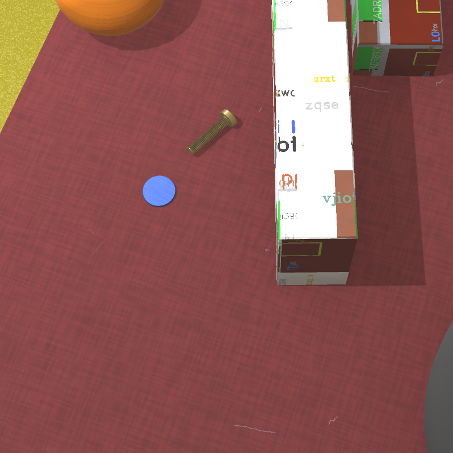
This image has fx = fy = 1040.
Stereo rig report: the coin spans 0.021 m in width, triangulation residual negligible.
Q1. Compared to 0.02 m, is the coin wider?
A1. yep

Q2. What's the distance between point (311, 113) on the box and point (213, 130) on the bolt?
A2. about 0.106 m

